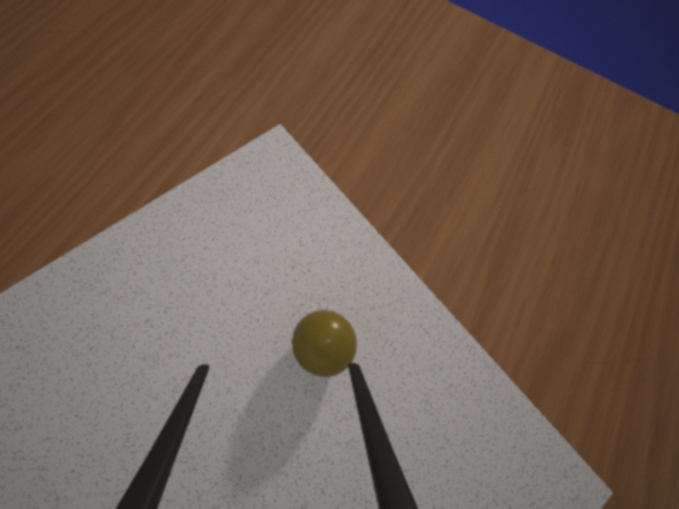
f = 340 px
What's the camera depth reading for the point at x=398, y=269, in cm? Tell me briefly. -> Close to 27.1 centimetres.
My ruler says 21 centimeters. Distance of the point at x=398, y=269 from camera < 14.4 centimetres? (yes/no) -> no
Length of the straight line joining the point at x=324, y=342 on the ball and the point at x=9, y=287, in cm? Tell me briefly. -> 17.4 centimetres
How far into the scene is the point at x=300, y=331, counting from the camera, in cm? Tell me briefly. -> That's 16.2 centimetres.
